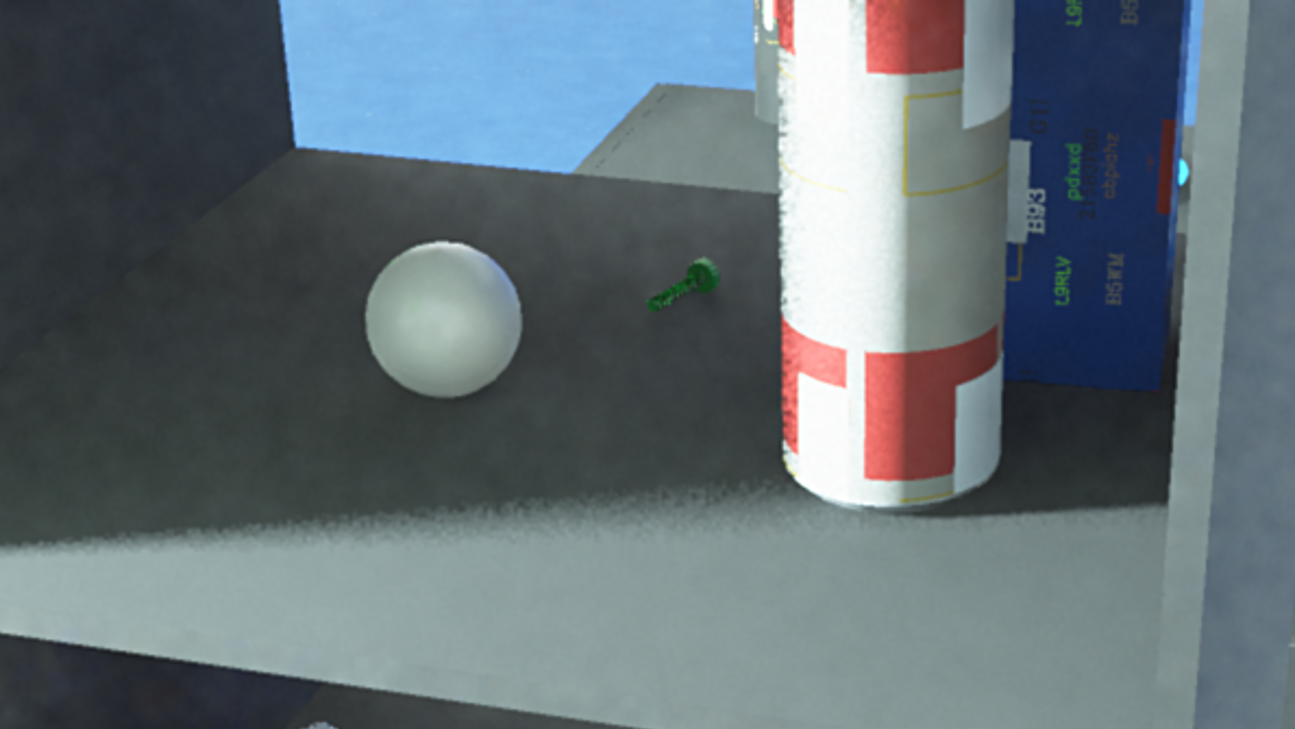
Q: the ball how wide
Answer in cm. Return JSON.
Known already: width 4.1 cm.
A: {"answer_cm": 4.1}
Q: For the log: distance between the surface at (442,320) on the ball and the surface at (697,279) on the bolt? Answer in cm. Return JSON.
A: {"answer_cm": 10.7}
